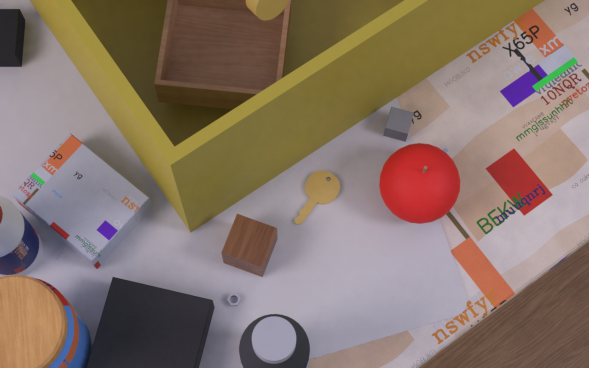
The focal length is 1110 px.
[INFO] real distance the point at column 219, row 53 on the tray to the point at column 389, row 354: 28 cm
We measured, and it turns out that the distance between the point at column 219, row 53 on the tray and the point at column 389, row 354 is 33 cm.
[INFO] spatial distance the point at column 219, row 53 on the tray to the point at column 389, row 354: 33 cm
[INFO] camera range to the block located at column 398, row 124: 106 cm
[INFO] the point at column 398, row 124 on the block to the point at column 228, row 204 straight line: 18 cm
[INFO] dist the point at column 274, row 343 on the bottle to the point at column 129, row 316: 19 cm
